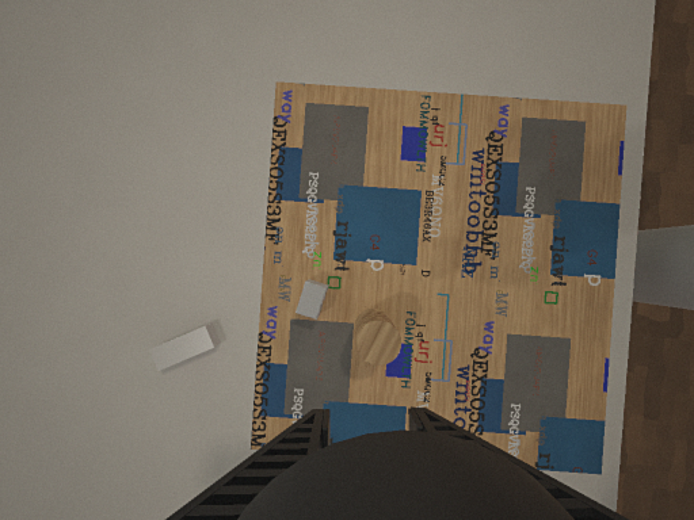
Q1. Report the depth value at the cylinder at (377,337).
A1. Approximately 26 cm

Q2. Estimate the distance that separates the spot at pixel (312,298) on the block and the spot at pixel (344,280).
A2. Approximately 4.5 cm

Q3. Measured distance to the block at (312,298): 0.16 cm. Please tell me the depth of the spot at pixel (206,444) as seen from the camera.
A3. Approximately 32.6 cm

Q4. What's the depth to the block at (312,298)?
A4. It looks closer to 29.3 cm, so I'd double-check that 0.16 cm.

